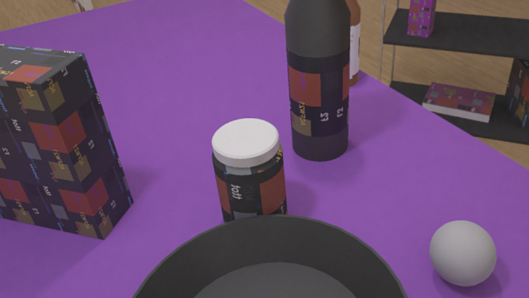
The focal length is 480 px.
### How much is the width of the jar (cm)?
6.9

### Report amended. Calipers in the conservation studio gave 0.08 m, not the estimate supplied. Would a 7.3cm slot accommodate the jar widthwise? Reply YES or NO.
NO

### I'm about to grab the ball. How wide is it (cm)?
6.7

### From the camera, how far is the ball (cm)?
49.7

